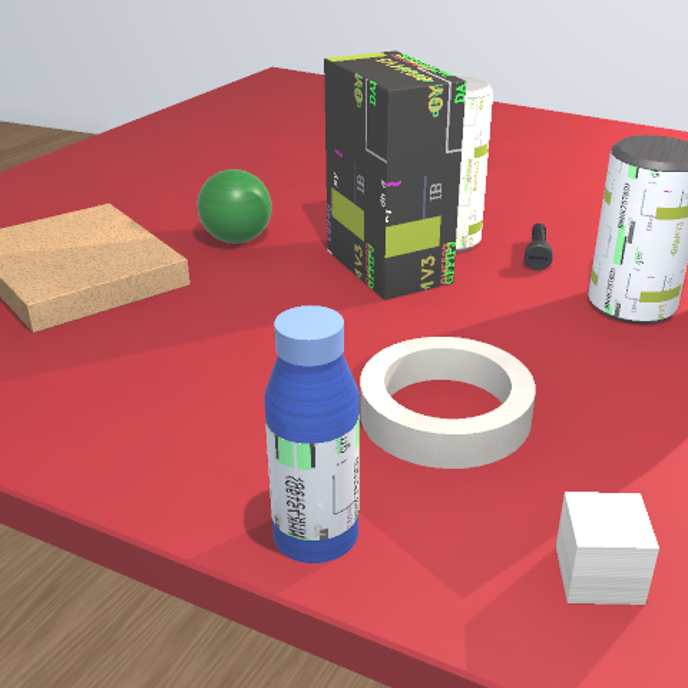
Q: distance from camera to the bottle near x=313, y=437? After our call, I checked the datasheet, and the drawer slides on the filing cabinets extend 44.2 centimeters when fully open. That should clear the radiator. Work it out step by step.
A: Actual size ≈ 4.1 cm
Edge pixels: (267, 434), (357, 434)
Apparent size = 357 − 267 = 90 px
Focal length ≈ 880 px
Distance from the camera = focal length × actual size ÷ apparent size = 880 × 4.1 ÷ 90 = 40.1 cm
